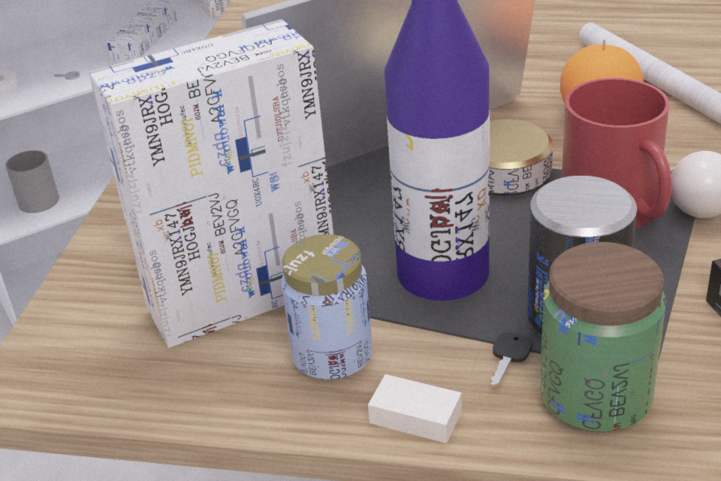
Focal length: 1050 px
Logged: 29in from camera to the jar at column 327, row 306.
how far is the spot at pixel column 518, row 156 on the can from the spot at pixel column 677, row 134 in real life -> 7.4in
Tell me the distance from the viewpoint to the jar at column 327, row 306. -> 29in
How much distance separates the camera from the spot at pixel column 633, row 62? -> 40.1in
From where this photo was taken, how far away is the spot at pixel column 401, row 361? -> 31.4in
